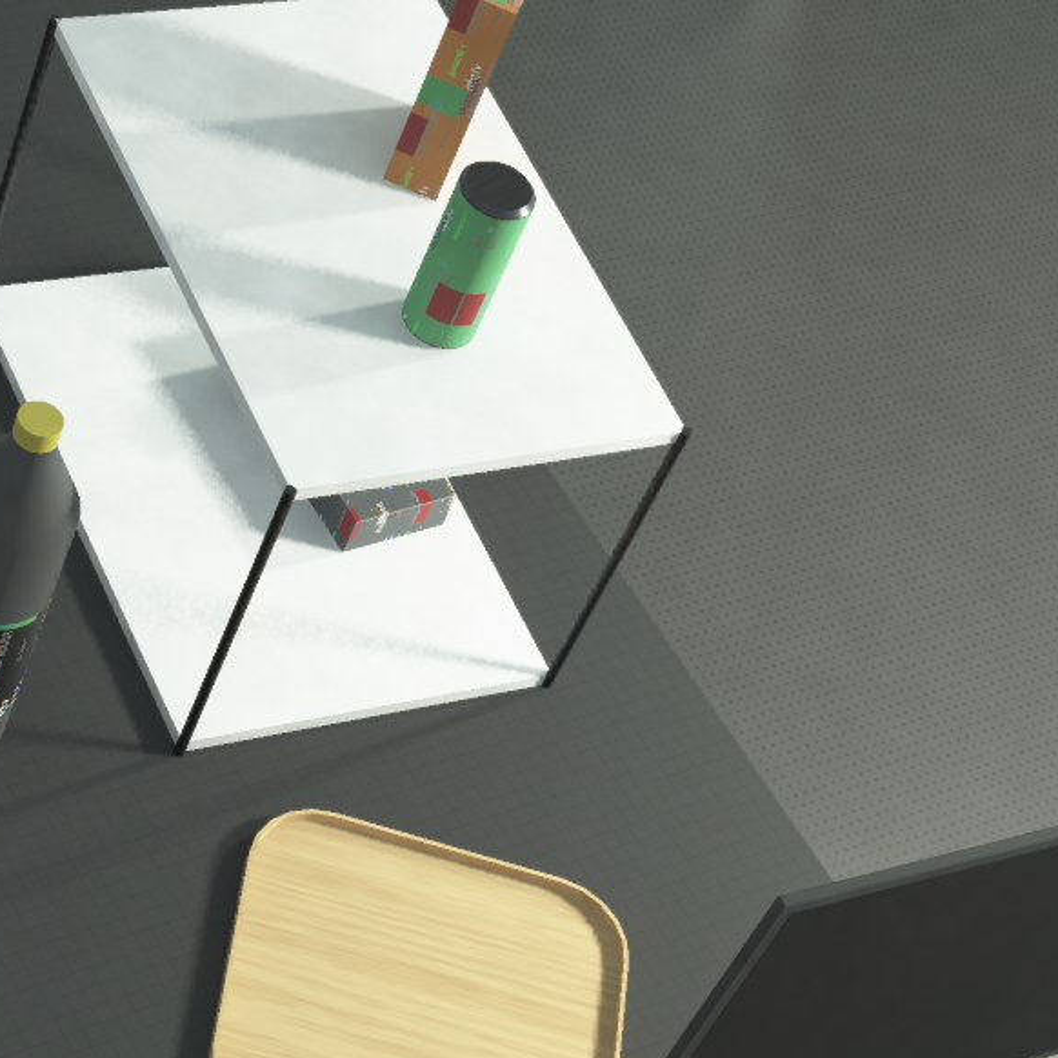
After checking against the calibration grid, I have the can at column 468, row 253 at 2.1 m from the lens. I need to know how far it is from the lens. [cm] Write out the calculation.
Distance from the camera = 210.0 cm (given)
Answer: 210.0 cm
